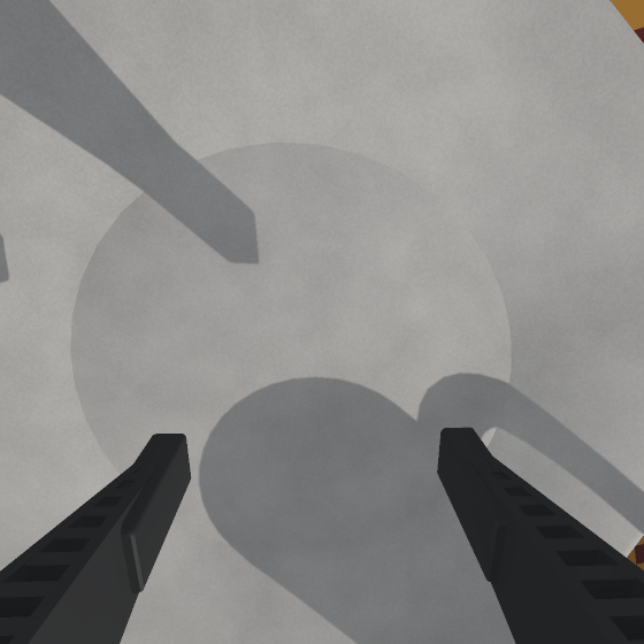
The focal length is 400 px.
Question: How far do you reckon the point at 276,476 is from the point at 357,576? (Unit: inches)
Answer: 2.1in.

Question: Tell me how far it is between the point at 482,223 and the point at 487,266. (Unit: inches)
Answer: 0.5in.

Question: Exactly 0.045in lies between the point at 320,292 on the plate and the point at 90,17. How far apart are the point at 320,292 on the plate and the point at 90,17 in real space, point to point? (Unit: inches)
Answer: About 3.7in, going by the photo. Is 0.045in a typo?

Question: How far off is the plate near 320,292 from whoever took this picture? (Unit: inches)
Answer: 5.2in.

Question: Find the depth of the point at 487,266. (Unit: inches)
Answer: 5.1in.

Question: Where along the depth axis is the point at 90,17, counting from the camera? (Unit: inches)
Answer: 4in.

